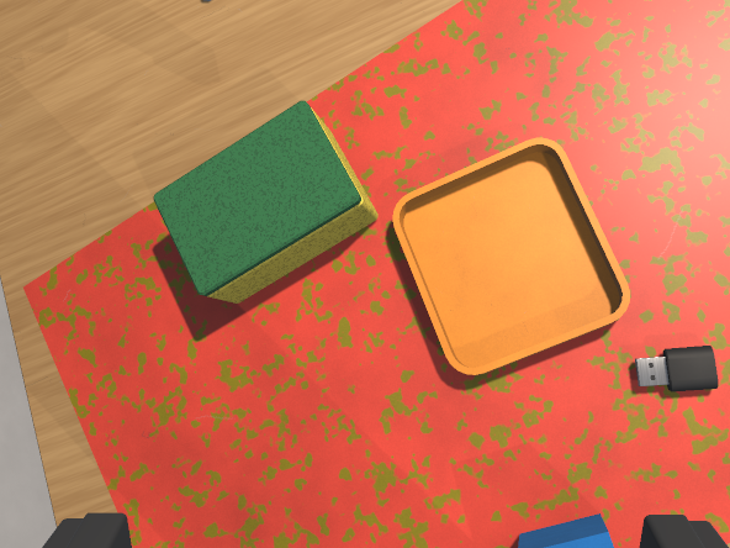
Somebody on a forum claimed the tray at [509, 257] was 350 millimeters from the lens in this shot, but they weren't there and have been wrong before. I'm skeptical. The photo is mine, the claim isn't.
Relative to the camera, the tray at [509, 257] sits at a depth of 321 millimeters.
